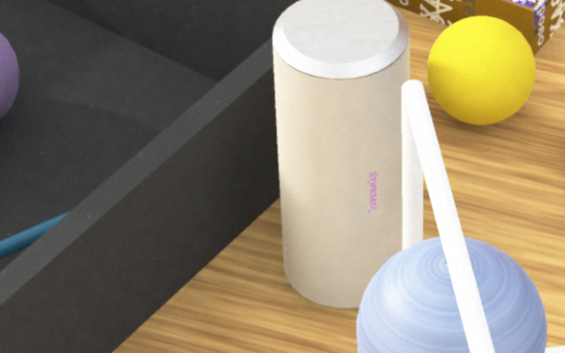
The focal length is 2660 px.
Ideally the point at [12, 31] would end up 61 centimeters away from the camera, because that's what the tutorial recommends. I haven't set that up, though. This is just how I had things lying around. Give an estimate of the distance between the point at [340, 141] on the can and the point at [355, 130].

about 0.8 centimeters

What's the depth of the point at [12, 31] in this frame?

about 124.1 centimeters

